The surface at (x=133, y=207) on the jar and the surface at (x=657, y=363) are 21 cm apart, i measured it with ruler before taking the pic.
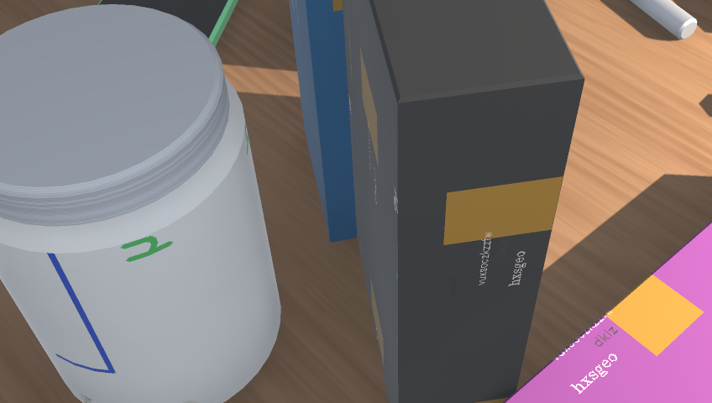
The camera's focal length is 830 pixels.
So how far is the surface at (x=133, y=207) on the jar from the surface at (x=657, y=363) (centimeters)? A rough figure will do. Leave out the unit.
21

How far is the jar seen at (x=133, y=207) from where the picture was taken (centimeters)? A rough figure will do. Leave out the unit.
27

